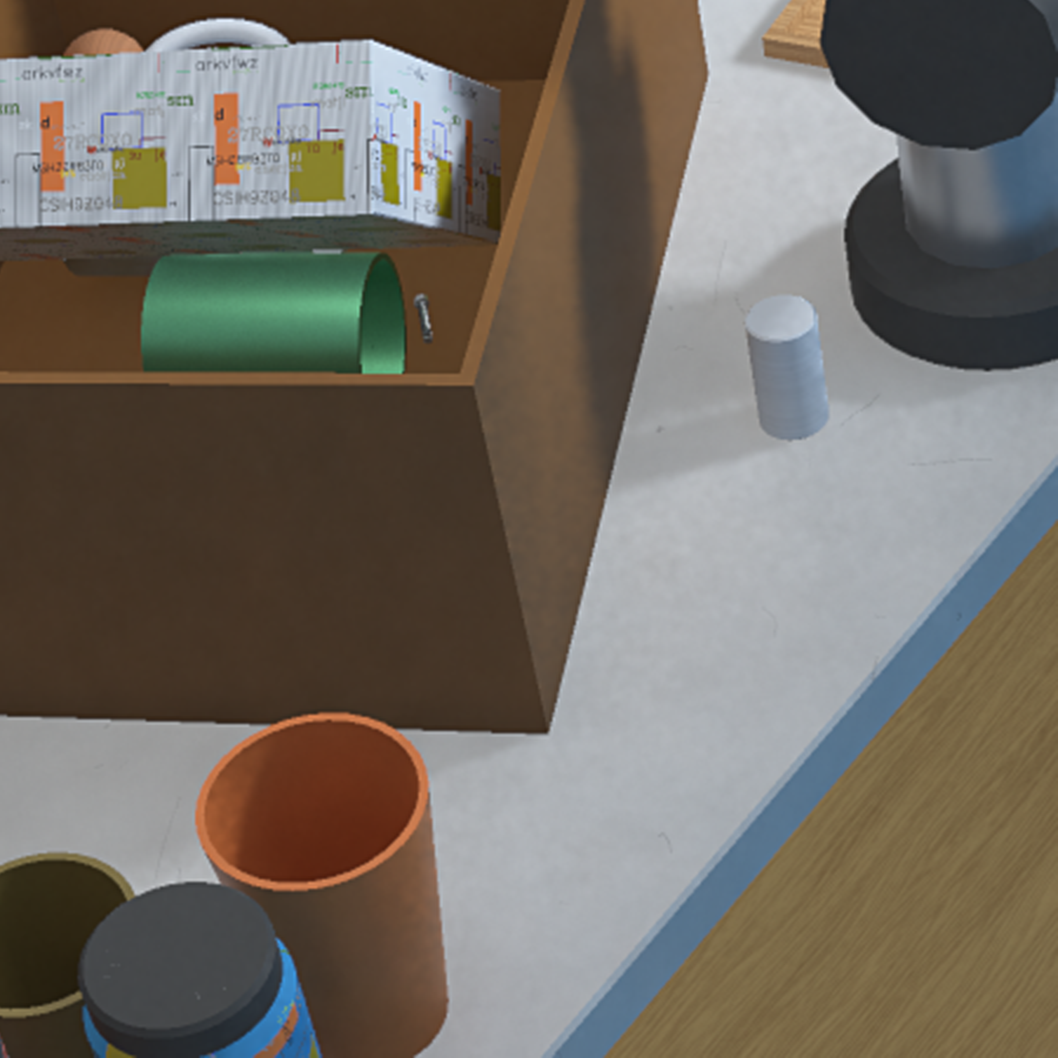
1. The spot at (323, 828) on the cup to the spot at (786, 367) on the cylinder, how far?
approximately 0.29 m
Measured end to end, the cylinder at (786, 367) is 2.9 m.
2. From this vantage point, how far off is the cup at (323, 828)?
approximately 1.21 m
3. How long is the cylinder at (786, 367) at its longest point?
Roughly 0.06 m. The 2.9 m figure must have the wrong number or unit.
